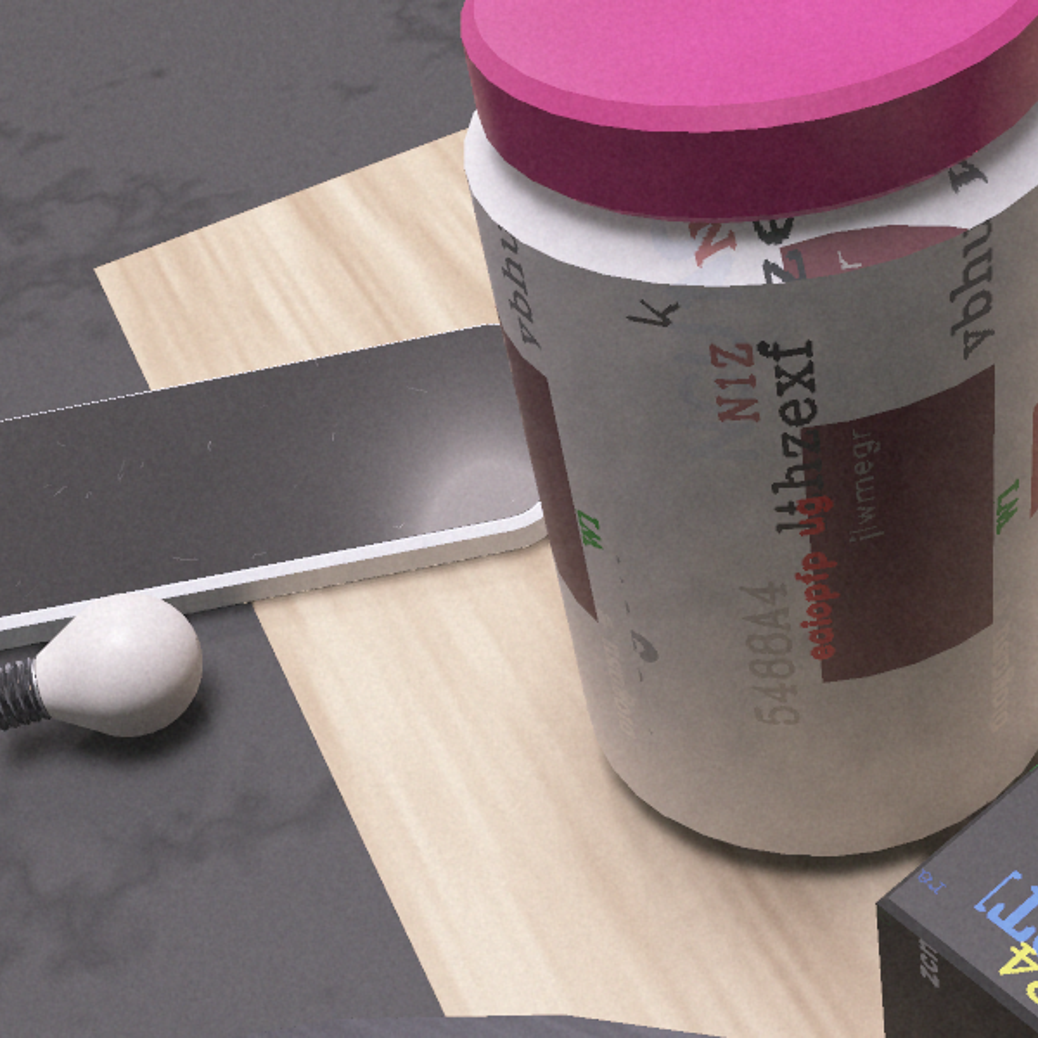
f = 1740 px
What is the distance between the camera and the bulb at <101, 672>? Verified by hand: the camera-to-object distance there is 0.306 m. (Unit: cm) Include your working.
Distance ≈ 30.6 cm (from the question)
Answer: 30.6 cm
